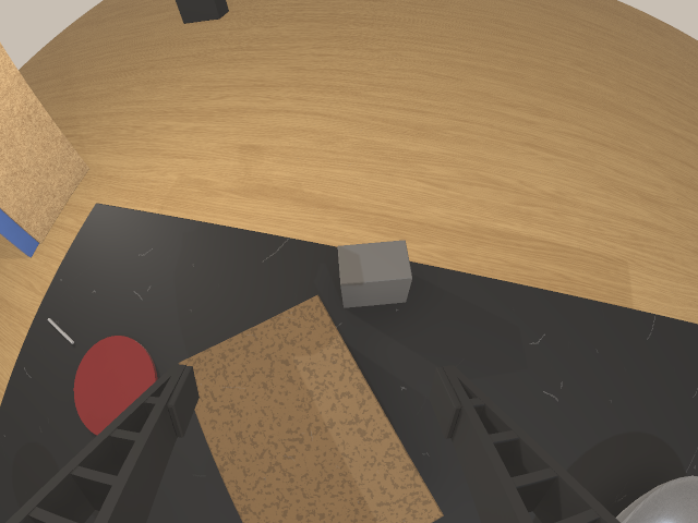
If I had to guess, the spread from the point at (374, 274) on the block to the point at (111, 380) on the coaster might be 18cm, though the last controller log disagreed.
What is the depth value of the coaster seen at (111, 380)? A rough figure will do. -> The depth of the coaster seen at (111, 380) is 25cm.
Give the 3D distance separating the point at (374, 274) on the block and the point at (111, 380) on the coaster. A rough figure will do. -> A string stretched from the point at (374, 274) on the block to the point at (111, 380) on the coaster would measure 24cm.
